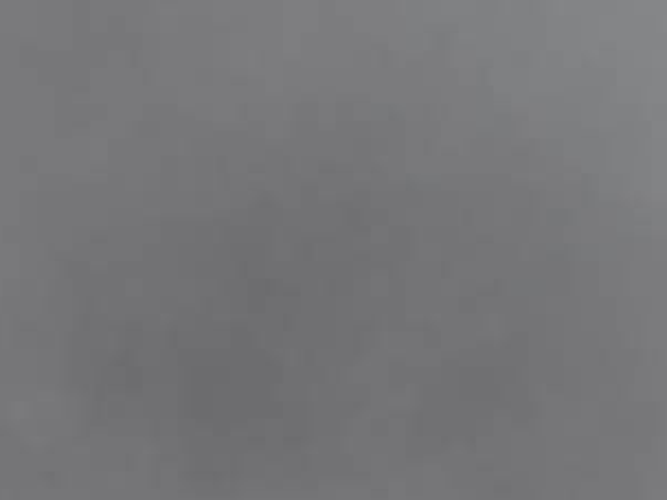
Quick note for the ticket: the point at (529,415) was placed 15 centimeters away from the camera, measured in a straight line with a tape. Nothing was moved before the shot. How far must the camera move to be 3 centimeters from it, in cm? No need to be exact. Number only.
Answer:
12
